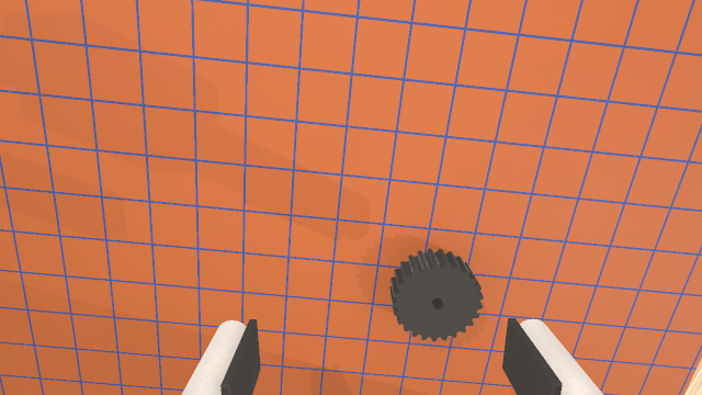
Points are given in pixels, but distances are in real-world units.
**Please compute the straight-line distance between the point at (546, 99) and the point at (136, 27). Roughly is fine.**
Just about 6 in.

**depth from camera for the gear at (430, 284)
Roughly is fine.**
It's 6 in away.

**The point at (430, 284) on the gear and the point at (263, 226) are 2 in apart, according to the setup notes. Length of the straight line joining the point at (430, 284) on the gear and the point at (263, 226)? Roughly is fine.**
Straight line: 2 in.

